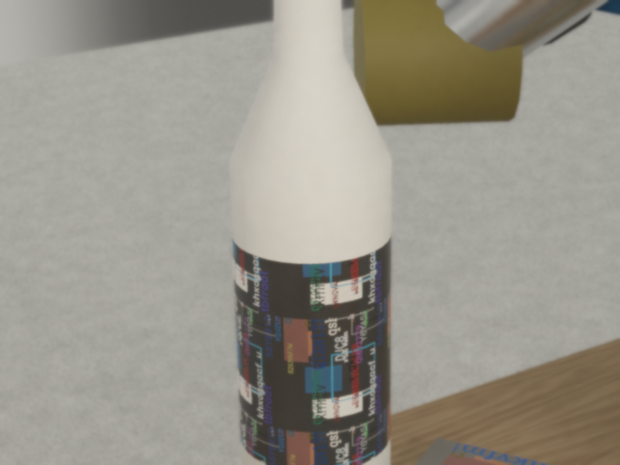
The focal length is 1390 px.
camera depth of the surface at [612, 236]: 3326 millimetres.
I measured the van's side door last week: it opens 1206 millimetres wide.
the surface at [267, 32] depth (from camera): 5228 millimetres.
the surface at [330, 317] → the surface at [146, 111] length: 3750 millimetres.
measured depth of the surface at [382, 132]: 4097 millimetres.
